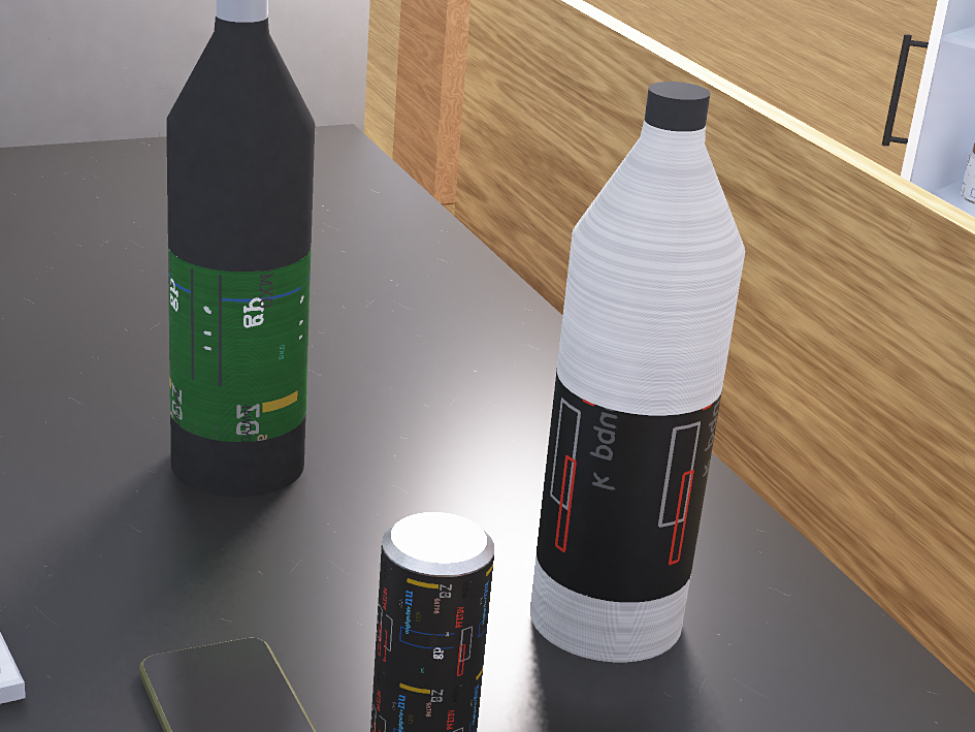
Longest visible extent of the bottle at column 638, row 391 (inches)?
around 12.4 inches
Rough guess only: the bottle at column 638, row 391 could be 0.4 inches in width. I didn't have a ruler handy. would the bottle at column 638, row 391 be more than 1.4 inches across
yes
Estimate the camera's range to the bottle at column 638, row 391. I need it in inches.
around 33.2 inches
